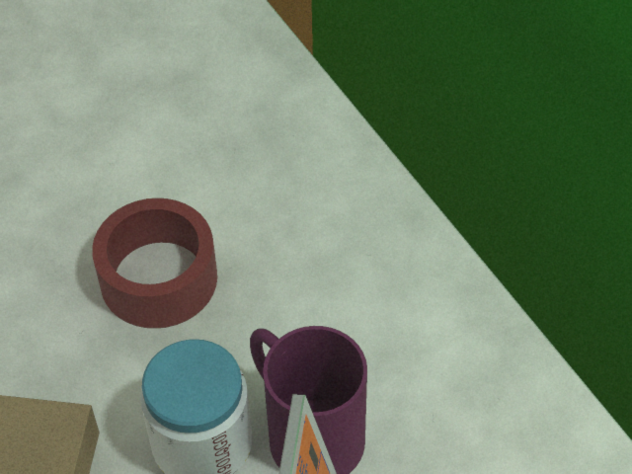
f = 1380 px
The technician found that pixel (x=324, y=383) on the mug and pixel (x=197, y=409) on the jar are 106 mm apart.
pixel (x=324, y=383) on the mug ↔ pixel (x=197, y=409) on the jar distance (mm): 106
